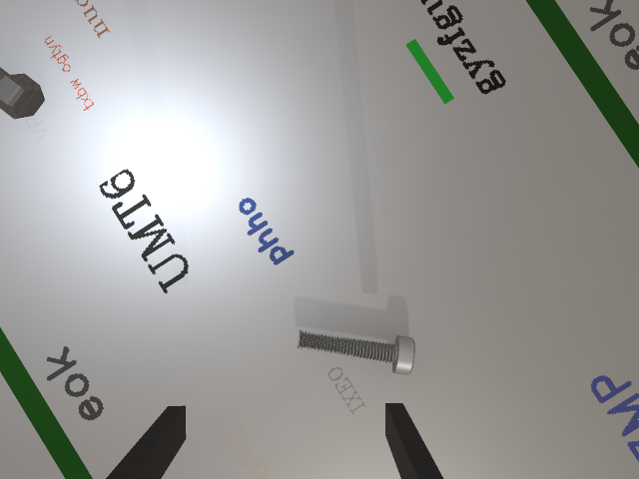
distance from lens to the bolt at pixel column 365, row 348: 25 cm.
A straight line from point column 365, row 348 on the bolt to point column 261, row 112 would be 14 cm long.
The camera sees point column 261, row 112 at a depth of 27 cm.
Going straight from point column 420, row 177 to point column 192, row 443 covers 20 cm.
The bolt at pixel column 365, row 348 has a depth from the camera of 25 cm.
